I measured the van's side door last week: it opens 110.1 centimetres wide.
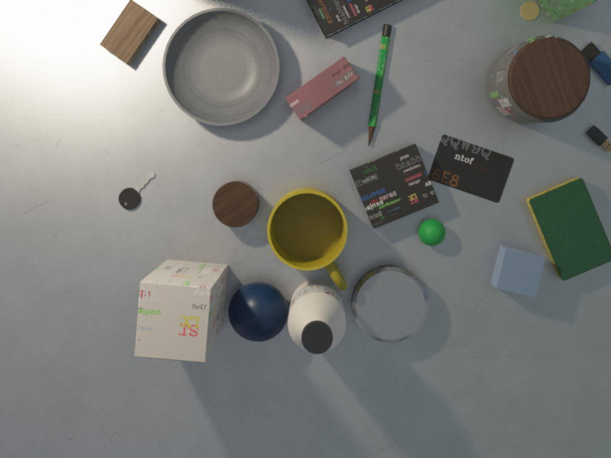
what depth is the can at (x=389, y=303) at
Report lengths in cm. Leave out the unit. 136.7
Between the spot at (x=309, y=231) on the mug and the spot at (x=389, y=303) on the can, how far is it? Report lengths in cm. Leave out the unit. 12.2
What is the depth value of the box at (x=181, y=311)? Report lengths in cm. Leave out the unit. 118.4
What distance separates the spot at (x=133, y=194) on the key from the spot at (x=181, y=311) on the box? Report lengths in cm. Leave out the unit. 25.1
